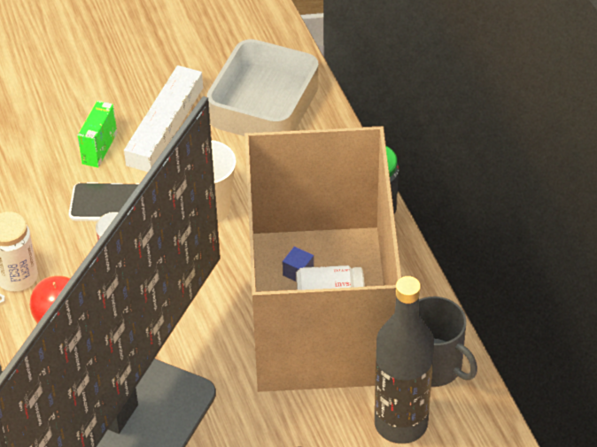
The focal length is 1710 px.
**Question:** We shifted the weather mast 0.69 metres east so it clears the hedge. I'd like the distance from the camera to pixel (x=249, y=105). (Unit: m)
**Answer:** 2.82 metres

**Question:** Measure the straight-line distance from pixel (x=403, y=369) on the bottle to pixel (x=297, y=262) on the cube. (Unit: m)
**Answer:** 0.36 metres

